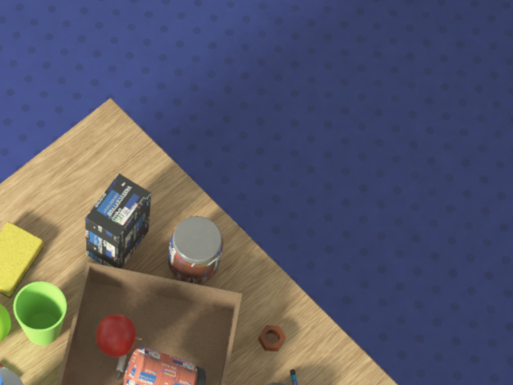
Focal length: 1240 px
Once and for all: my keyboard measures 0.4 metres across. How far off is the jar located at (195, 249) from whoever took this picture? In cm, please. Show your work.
Real size ≈ 8.4 cm
Endpoints: (170, 244), (221, 254)
Size in pixels = sqrt((221 - 170)^2 + (254 - 244)^2) = 52 px
Distance from the camera = focal length * real size / size in pixels = 1240 * 8.4 / 52 = 200.3 cm
